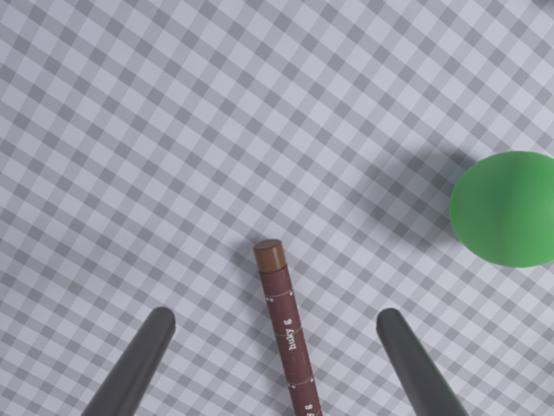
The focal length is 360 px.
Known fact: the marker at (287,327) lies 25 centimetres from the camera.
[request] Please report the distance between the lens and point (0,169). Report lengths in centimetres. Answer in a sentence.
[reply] Along the camera's viewing axis, point (0,169) is 24.3 centimetres out.
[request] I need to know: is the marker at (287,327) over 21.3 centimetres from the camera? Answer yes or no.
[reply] yes
